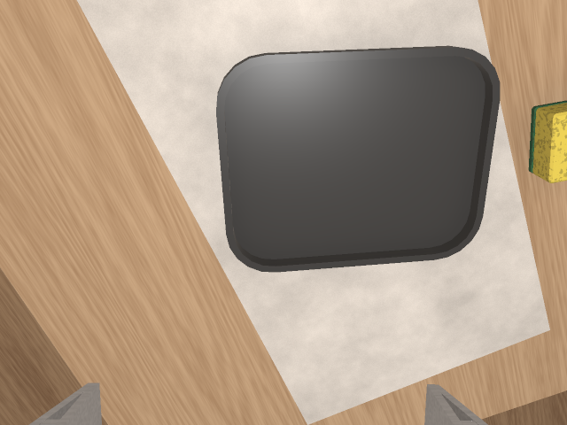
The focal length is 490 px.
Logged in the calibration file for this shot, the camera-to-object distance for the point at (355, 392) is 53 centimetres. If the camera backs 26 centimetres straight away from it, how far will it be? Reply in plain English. That comes to 79 centimetres.
